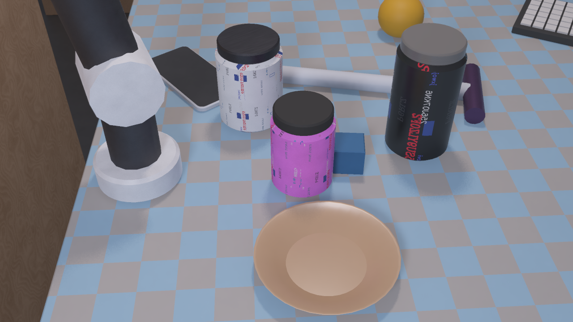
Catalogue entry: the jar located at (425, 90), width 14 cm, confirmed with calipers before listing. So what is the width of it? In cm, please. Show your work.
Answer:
Actual size = 14.0 cm (as stated)
Answer: 14.0 cm
